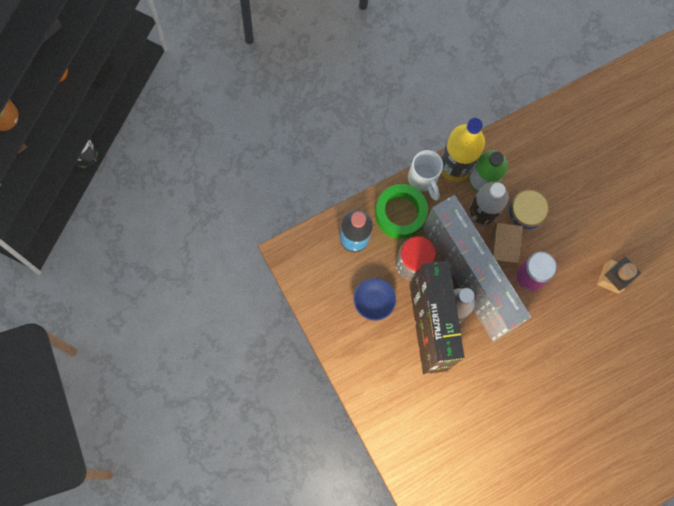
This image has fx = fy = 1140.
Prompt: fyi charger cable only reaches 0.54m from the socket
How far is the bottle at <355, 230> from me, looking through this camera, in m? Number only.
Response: 2.38

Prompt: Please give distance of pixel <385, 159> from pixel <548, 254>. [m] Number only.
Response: 1.2

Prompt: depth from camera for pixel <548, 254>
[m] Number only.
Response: 2.42

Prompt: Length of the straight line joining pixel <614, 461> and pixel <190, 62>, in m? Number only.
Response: 1.87

